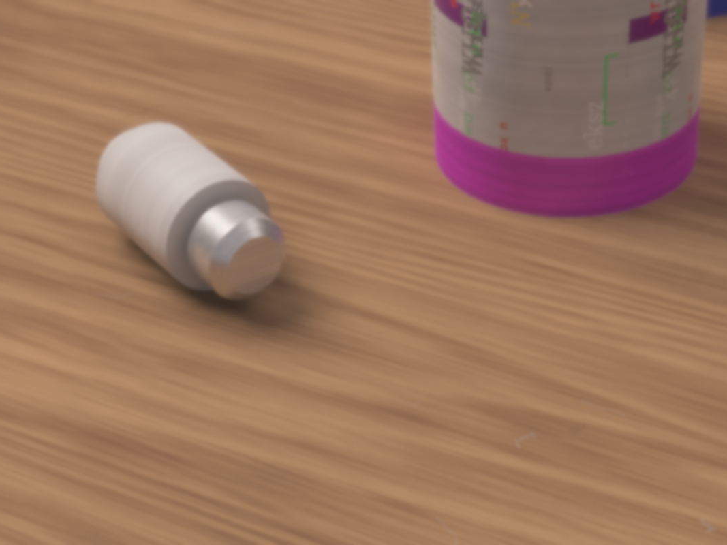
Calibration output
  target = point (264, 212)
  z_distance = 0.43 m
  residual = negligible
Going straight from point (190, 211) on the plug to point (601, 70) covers 0.1 m.
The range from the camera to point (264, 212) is 0.43 m.
